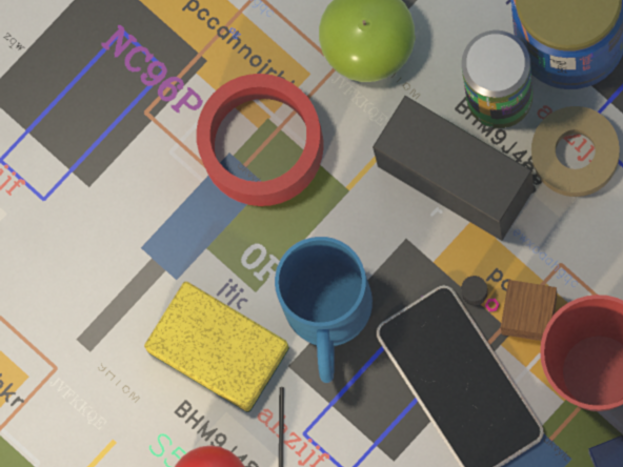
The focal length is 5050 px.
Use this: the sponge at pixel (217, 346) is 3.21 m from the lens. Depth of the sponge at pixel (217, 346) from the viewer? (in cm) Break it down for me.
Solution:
Depth ≈ 321.0 cm (from the question)
There's nothing to calculate: the depth is 321.0 cm.
